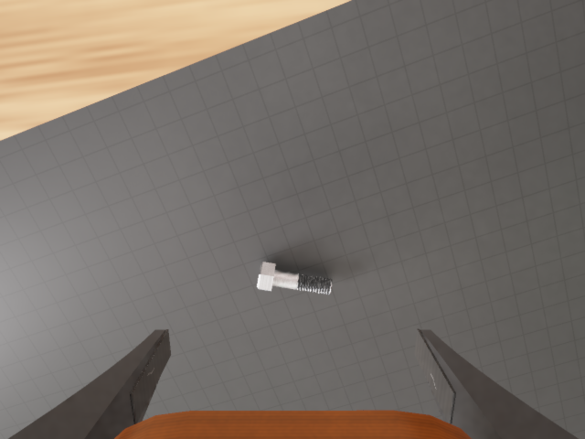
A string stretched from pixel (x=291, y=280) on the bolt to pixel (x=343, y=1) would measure 5 in.
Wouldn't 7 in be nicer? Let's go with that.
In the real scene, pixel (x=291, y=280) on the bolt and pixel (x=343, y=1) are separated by 5 in, point to point.
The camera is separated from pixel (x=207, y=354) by 8 in.
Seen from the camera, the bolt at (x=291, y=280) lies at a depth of 7 in.
